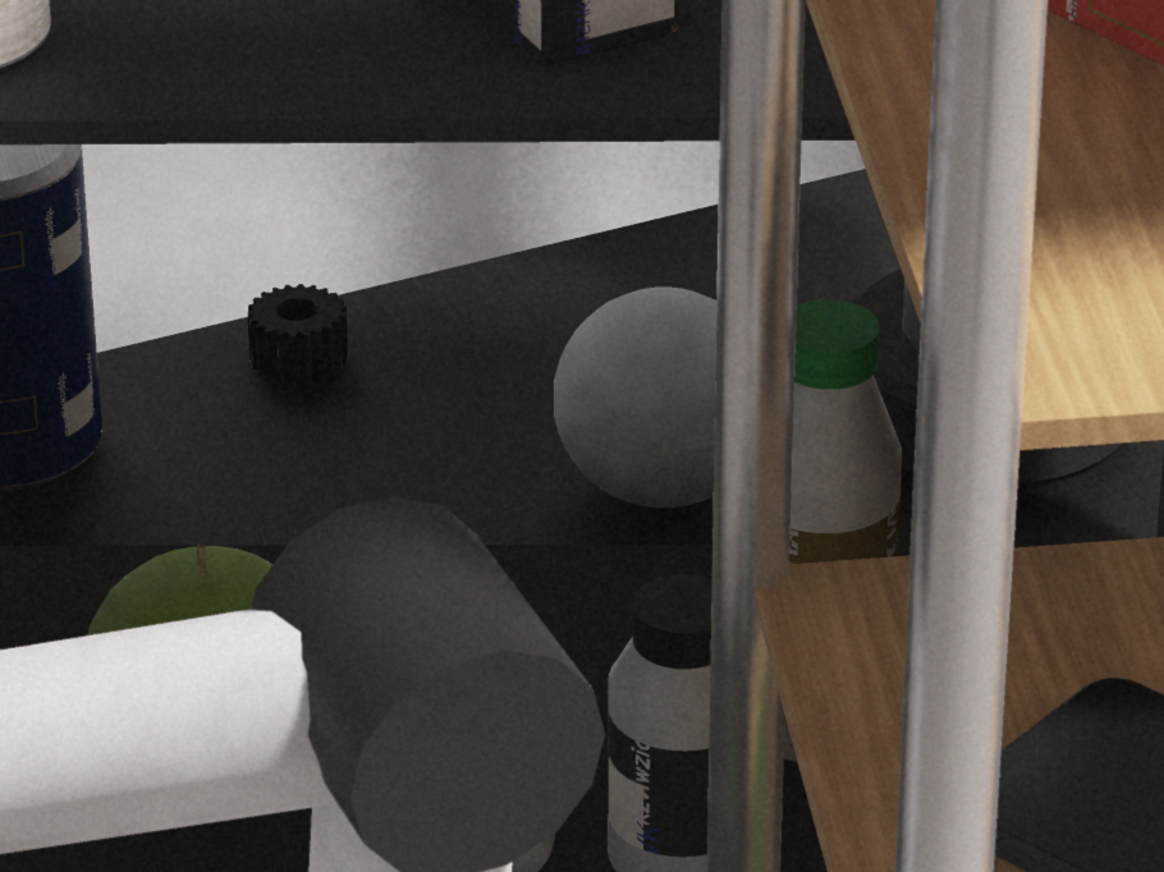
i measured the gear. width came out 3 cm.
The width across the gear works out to 3 cm.
